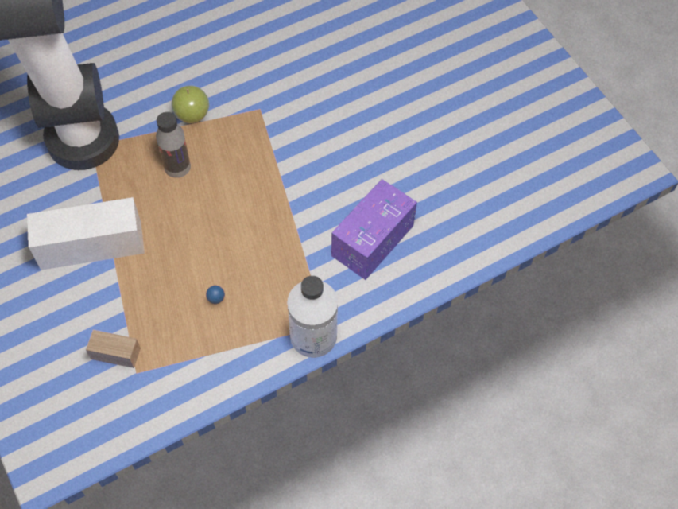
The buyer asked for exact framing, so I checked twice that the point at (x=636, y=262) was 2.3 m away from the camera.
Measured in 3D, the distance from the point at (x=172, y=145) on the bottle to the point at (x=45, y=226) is 0.23 m.
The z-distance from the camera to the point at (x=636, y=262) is 2.3 m.
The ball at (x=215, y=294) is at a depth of 1.47 m.
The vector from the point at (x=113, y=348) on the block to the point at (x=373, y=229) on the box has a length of 0.42 m.
